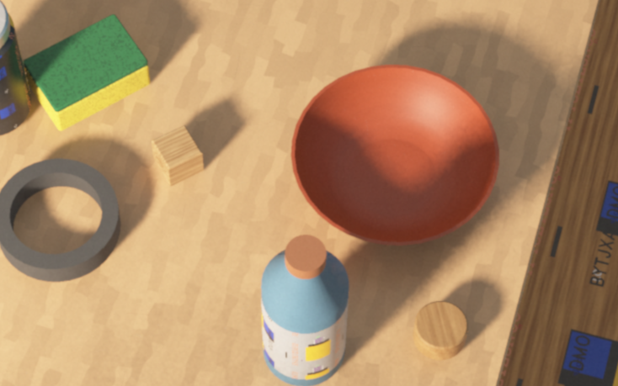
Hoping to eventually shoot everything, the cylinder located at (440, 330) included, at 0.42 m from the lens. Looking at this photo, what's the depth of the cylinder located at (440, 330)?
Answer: 1.51 m
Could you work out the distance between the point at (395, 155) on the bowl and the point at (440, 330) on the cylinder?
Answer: 0.18 m
